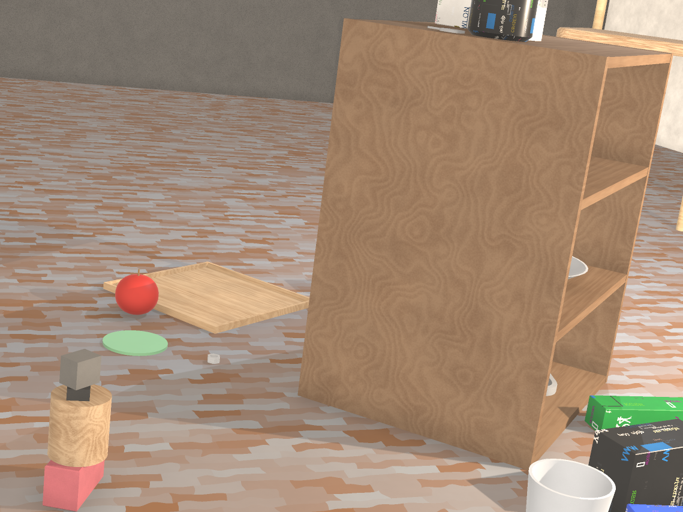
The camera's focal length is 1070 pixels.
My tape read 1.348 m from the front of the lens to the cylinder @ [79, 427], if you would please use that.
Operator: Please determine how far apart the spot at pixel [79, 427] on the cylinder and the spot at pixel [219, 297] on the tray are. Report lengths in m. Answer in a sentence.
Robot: I get 0.952 m.
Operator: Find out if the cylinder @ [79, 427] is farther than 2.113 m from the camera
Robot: no
